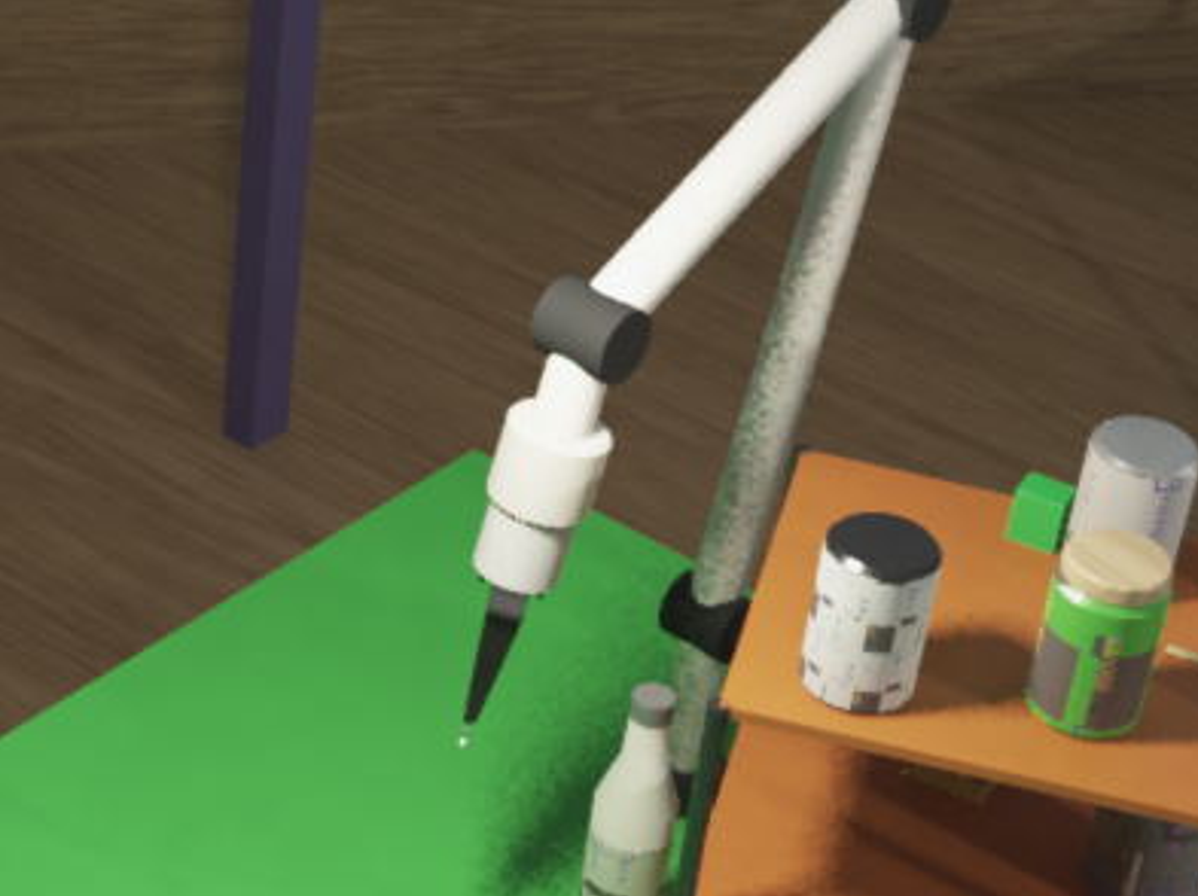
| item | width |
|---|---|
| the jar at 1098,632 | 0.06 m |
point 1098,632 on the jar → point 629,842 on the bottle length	0.35 m
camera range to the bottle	1.9 m
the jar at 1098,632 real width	0.06 m
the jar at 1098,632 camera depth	1.66 m
